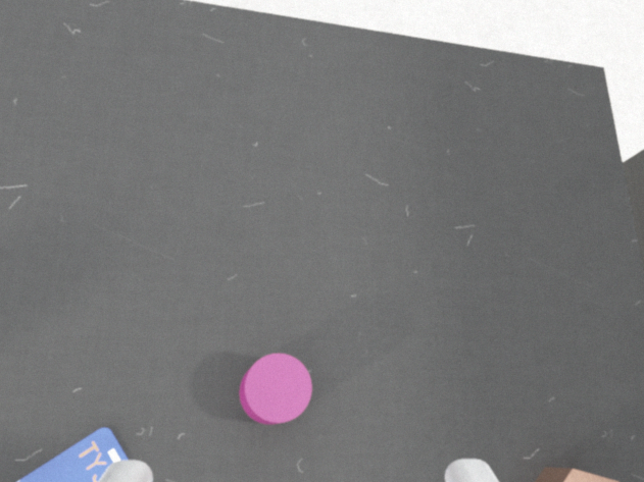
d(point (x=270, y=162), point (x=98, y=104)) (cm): 8
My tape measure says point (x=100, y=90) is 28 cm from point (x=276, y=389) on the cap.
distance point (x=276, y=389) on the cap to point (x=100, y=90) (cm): 28
